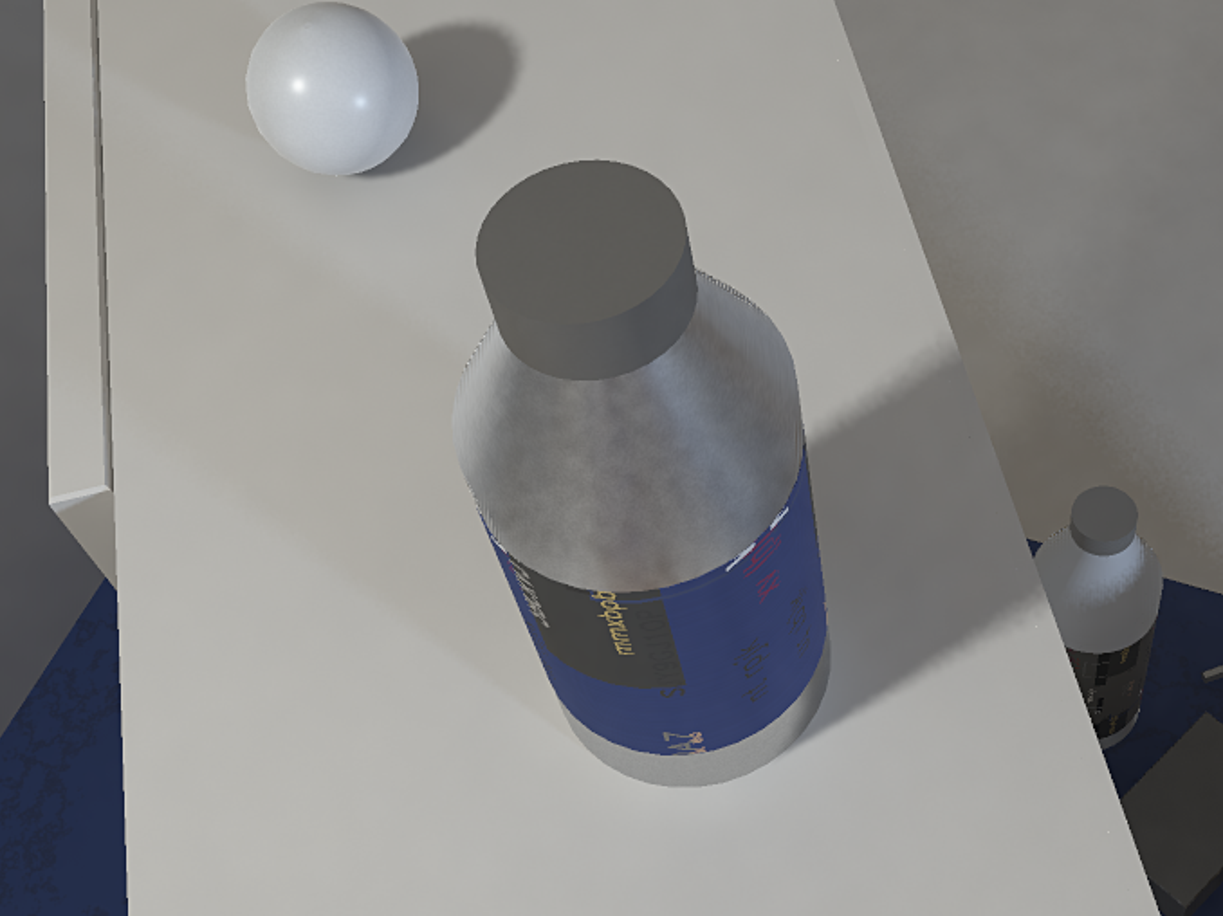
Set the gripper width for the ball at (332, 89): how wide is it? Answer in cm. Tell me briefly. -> Just about 3.8 centimetres.
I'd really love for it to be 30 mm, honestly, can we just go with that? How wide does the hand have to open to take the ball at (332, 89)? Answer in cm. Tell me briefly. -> 3.8 centimetres wide.
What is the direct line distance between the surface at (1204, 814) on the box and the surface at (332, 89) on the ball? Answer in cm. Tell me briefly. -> I get 65.5 centimetres.
